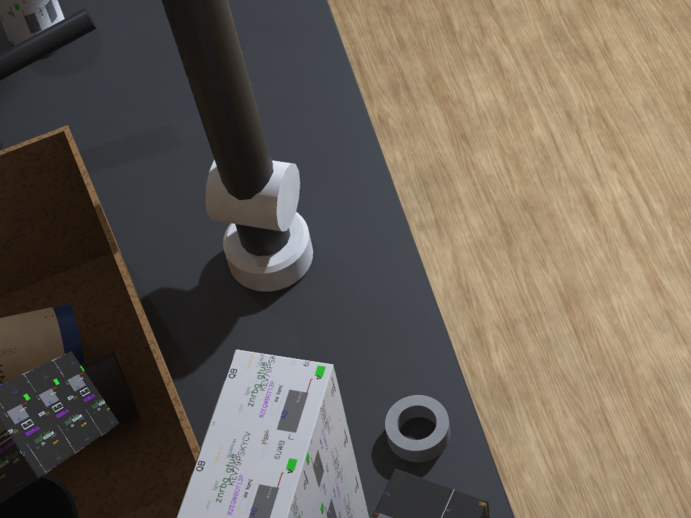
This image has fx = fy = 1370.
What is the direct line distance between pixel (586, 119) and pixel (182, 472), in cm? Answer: Somewhere around 119.2 centimeters.
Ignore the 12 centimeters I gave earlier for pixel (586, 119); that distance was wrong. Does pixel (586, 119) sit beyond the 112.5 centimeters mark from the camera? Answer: Yes
